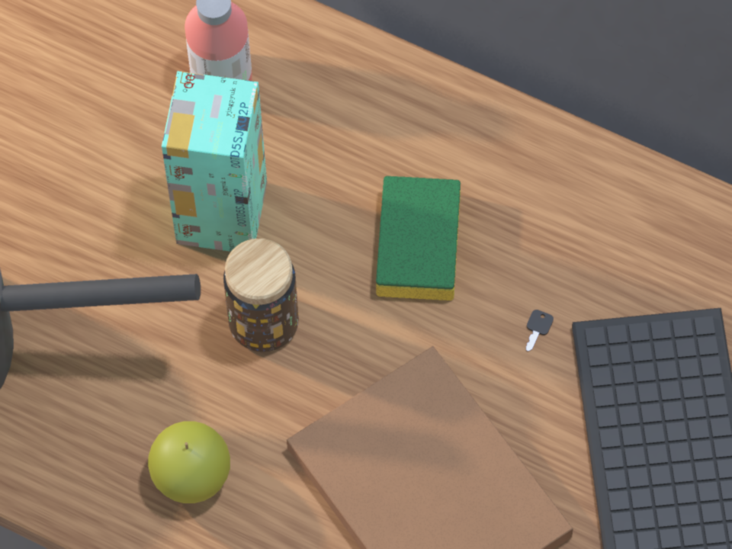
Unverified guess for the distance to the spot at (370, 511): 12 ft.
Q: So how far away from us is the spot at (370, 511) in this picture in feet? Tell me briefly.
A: 8.8 ft or so.
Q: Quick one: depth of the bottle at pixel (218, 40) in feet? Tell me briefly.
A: Roughly 9.2 ft.
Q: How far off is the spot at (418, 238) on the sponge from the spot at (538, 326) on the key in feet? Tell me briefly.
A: I'd say 0.4 ft.
